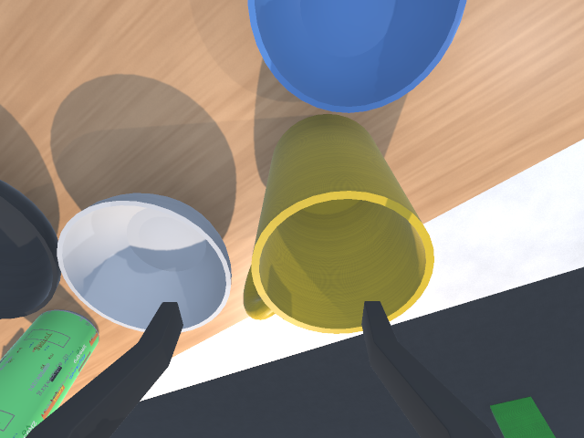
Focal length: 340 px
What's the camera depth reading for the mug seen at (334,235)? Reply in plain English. The camera depth at the mug seen at (334,235) is 207 millimeters.
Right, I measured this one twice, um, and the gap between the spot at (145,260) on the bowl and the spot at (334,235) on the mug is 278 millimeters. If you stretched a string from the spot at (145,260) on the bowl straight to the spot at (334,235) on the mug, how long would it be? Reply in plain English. Taking depth into account, the spot at (145,260) on the bowl and the spot at (334,235) on the mug are 278 millimeters apart.
